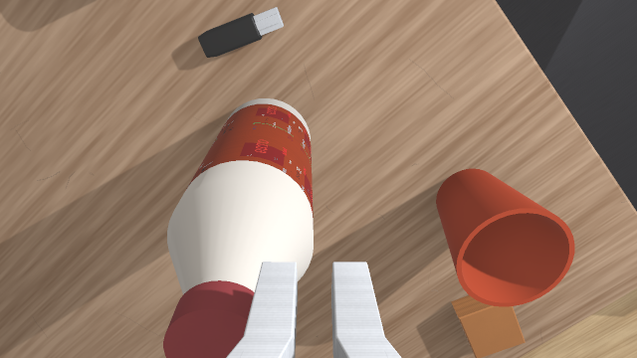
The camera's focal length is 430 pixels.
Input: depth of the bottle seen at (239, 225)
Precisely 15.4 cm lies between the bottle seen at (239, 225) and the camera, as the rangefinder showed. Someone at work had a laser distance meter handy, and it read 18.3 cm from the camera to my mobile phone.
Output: I'll go with the given 15.4 cm.
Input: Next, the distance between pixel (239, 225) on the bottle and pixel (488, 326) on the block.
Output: 27 cm
